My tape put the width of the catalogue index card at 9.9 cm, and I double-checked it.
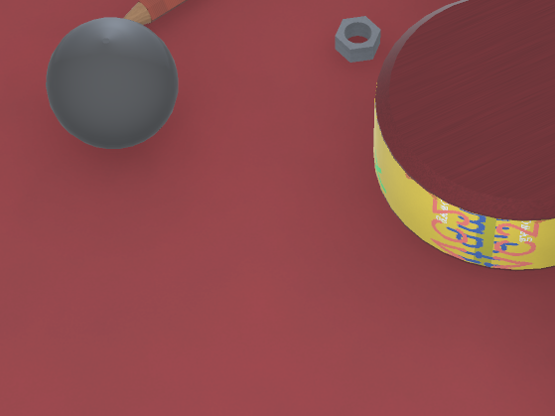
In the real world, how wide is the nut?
Width-wise, the nut comes in at 1.4 cm.
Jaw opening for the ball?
The physical width of the ball comes out to 3.9 cm.
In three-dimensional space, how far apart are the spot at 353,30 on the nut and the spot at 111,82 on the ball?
As the crow flies, the spot at 353,30 on the nut to the spot at 111,82 on the ball is 9.2 cm.
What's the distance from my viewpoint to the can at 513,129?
The range from the camera to the can at 513,129 is 57 cm.
